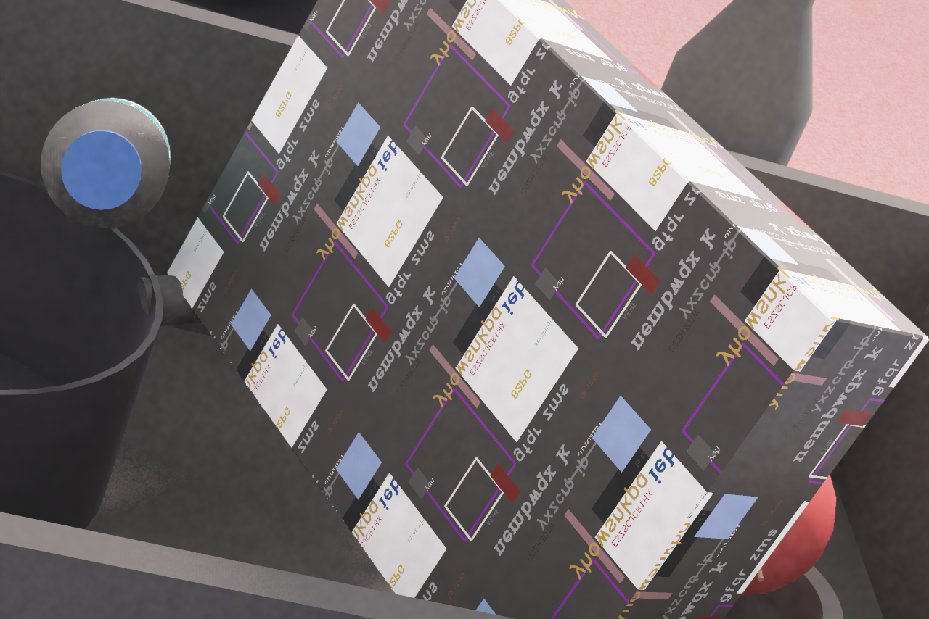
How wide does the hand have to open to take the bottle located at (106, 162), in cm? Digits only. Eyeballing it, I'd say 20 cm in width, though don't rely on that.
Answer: 5.2
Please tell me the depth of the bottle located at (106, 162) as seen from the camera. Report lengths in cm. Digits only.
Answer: 75.4
